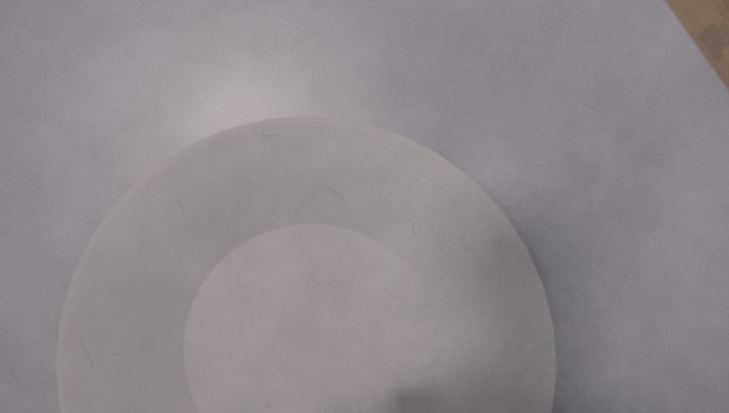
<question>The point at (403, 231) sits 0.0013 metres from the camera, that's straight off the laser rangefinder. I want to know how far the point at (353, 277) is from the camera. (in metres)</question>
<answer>around 0.202 metres</answer>
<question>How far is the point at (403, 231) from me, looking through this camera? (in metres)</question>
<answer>About 0.197 metres, going by the photo. Is 0.0013 metres a typo?</answer>
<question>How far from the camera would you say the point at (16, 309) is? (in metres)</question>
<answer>around 0.206 metres</answer>
